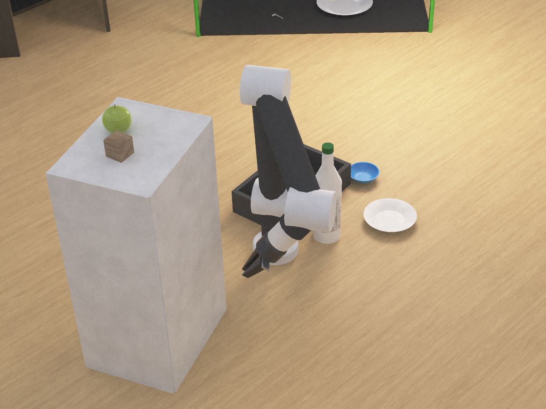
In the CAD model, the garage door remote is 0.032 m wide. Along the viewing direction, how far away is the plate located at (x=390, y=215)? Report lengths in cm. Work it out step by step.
Real span ~ 14.6 cm
Endpoints: (363, 215), (416, 215)
Span in pixels = 416 - 363 = 53 px
Focal length ~ 1020 px
Depth = focal length * real span / span in pixels = 1020 * 14.6 / 53 = 281.0 cm
